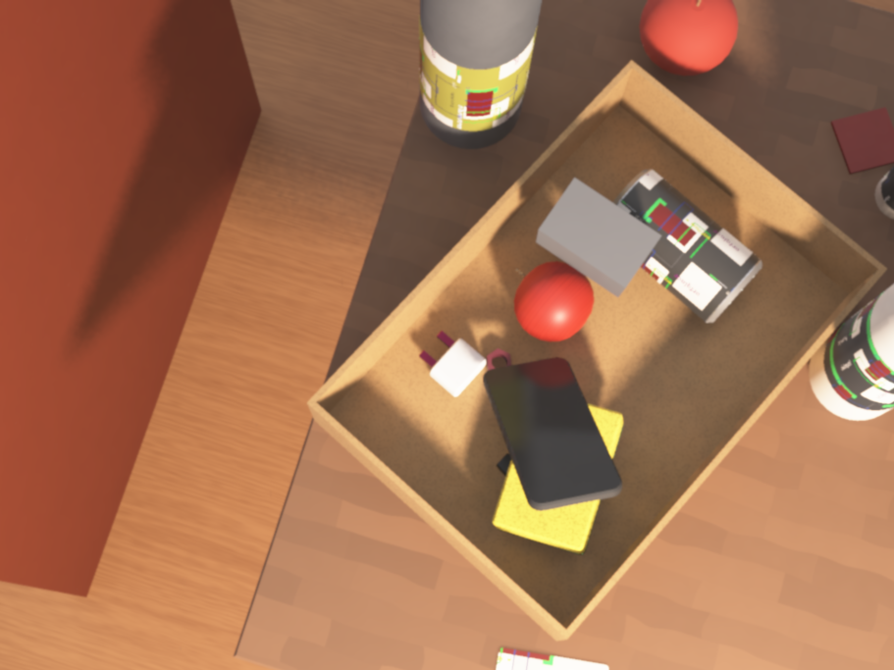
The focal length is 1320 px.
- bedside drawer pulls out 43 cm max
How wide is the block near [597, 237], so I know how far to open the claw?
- 7.7 cm
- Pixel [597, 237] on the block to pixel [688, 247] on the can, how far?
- 9 cm
